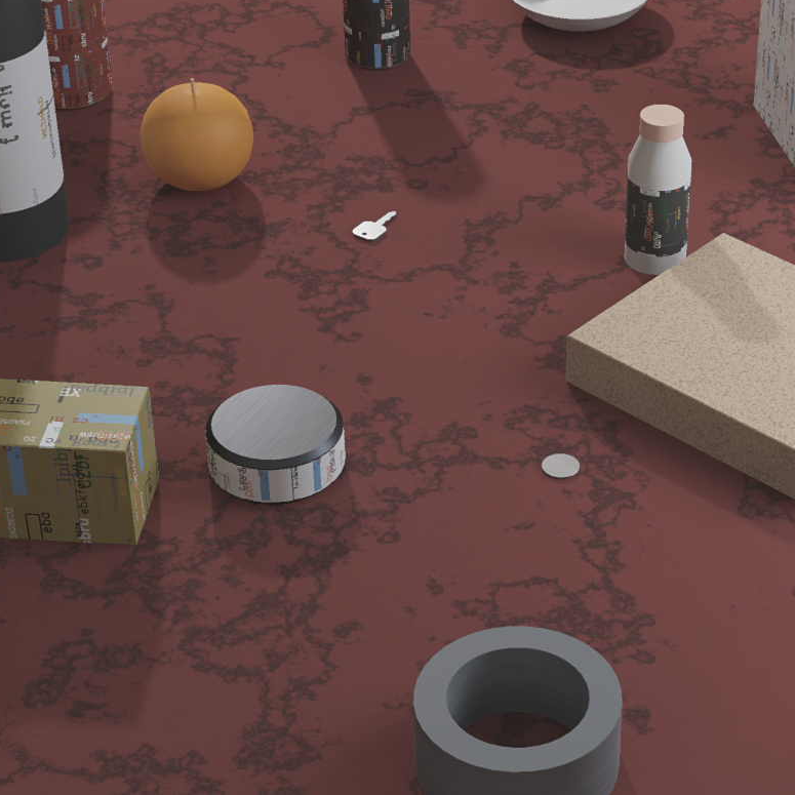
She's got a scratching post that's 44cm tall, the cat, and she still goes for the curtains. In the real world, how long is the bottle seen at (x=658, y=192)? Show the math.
Depth ≈ 161.9 cm
Edges: (653, 274), (662, 105)
Apparent size = √((662 − 653)² + (274 − 105)²) = 169 px
Focal length ≈ 2330 px
True size = depth × apparent size / focal length = 161.9 × 169 / 2330 = 11.7 cm
